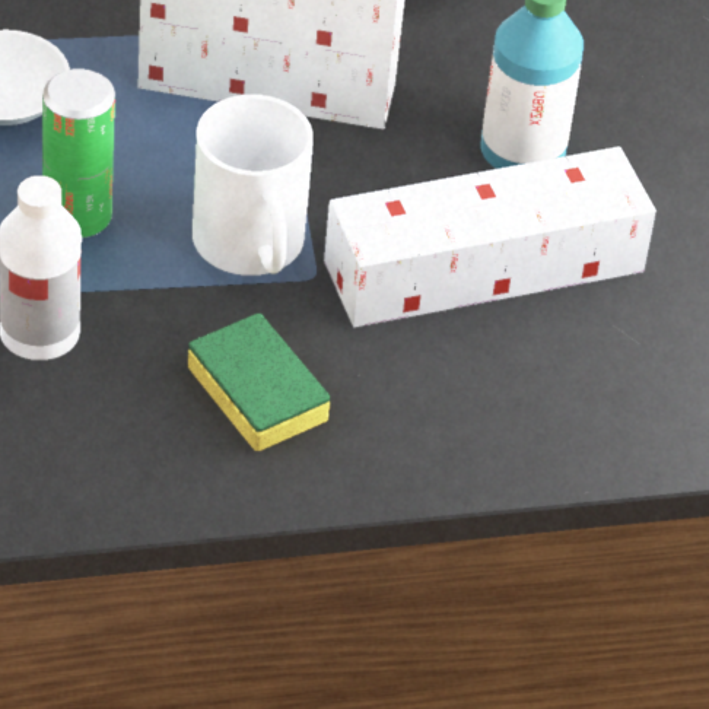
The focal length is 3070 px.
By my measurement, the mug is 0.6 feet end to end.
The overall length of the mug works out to 0.6 feet.
